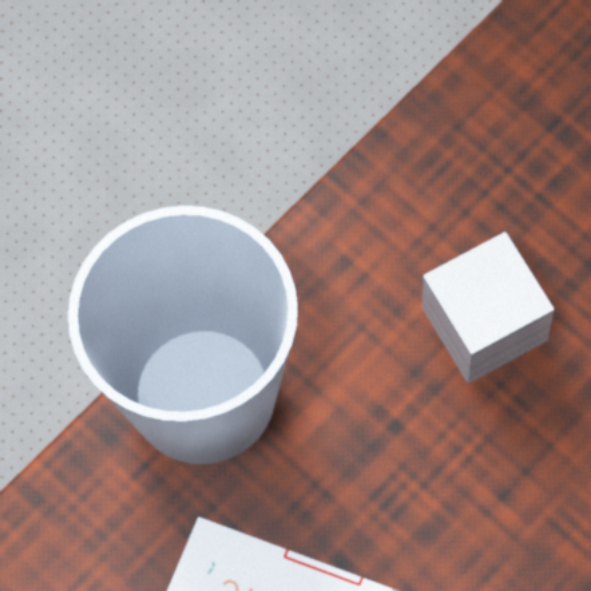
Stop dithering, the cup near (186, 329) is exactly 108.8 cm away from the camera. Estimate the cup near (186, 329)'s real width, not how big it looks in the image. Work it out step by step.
Distance ≈ 108.8 cm, as given
Endpoints: (71, 300), (286, 360)
Apparent span = √((286 − 71)² + (360 − 300)²) = 223 px
Focal length ≈ 2290 px
Physical span = distance × apparent span ÷ focal length = 108.8 × 223 ÷ 2290 = 10.6 cm
